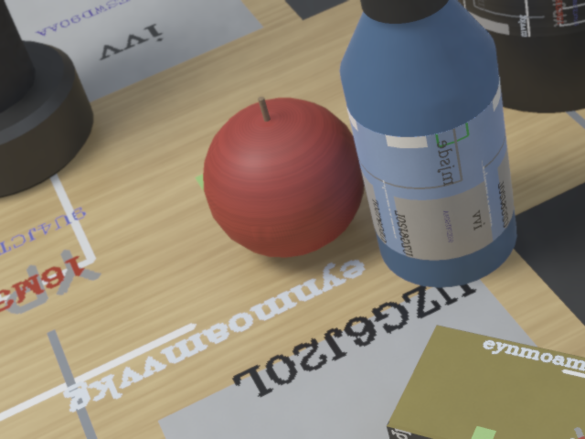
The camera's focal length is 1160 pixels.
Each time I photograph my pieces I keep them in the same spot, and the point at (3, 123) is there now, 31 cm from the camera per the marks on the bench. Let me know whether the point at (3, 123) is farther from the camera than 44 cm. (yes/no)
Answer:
No
